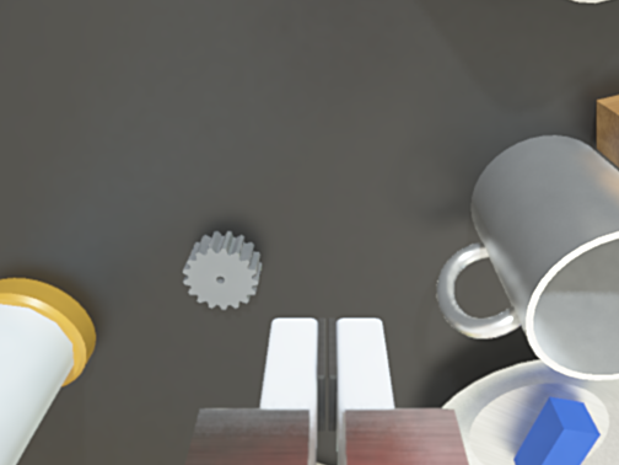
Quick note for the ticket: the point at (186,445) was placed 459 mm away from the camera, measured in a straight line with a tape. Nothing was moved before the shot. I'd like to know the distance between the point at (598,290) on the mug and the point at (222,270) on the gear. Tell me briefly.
Straight line: 225 mm.
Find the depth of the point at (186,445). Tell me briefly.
The stated value is 459 mm.
